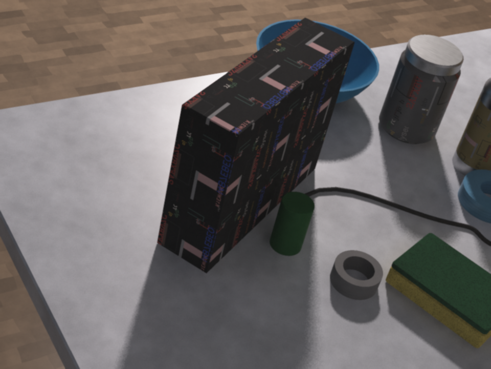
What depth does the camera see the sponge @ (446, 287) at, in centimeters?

88.5 cm

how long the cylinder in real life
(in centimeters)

6.5 cm

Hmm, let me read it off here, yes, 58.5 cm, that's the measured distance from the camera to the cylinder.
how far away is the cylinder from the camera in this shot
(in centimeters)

58.5 cm

